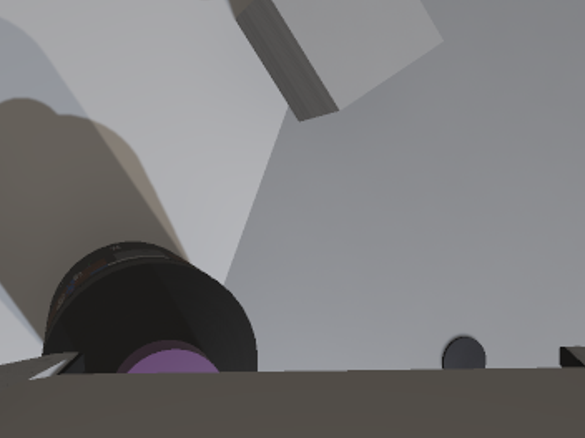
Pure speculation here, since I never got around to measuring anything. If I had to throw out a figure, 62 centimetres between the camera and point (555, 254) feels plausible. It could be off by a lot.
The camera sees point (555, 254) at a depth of 39.8 centimetres.
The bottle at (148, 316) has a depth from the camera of 22.5 centimetres.
